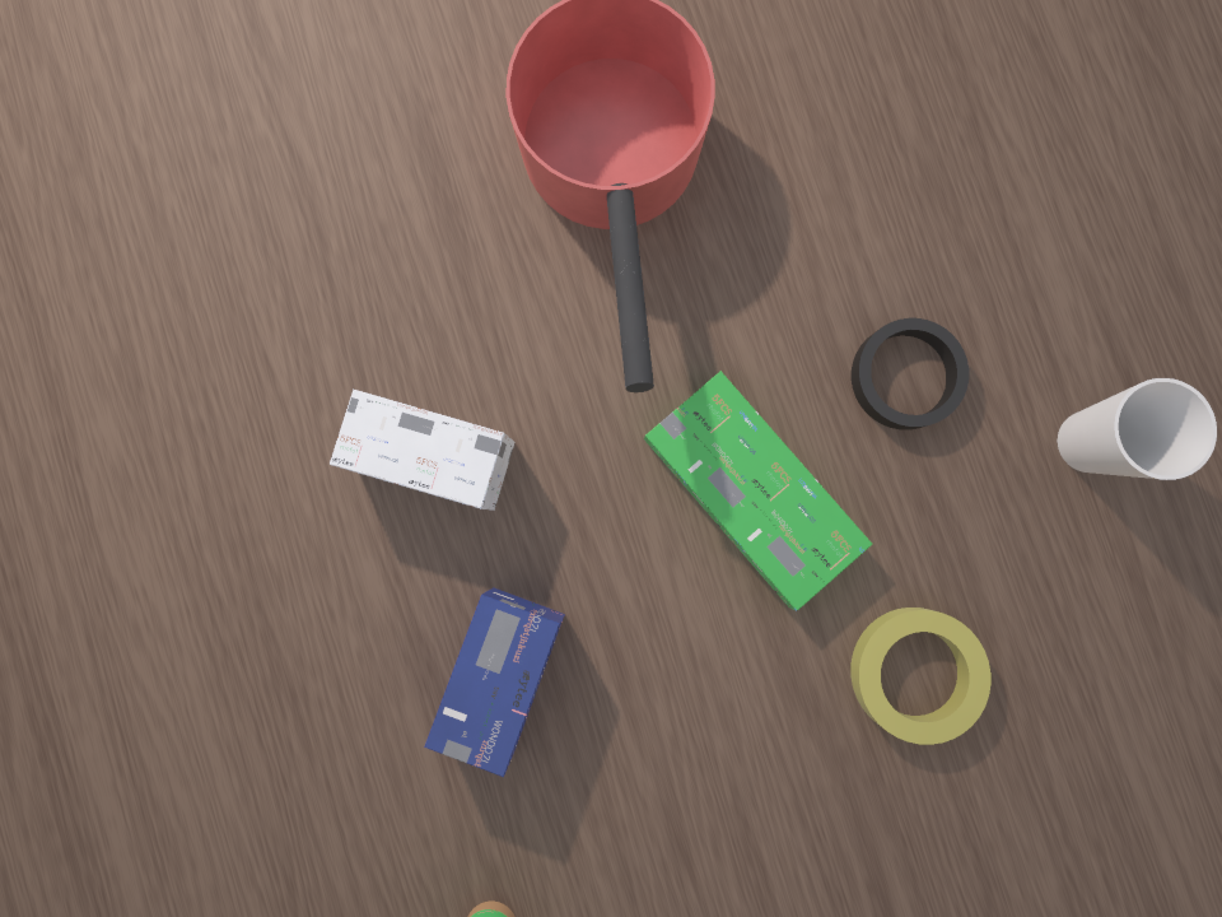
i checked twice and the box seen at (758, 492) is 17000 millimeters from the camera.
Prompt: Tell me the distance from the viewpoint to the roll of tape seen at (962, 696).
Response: 699 millimeters.

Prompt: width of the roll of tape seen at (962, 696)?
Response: 119 millimeters.

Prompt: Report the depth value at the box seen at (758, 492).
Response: Roughly 700 millimeters. The 17000 millimeters figure must have the wrong number or unit.

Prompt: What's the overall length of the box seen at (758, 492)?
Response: 197 millimeters.

